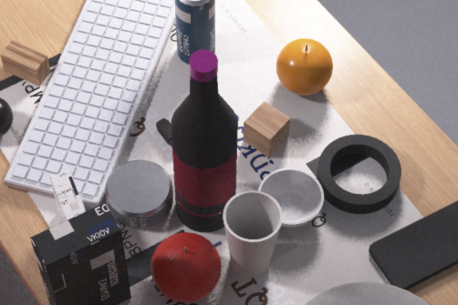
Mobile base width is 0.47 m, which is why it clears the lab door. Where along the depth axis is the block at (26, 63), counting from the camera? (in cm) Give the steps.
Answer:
Real span ≈ 6.7 cm
Edge pixels: (2, 52), (48, 73)
Span in pixels = √((48 - 2)² + (73 - 52)²) = 51 px
Focal length ≈ 1120 px
Distance = focal length · real span / span in pixels = 1120 · 6.7 / 51 = 147.1 cm
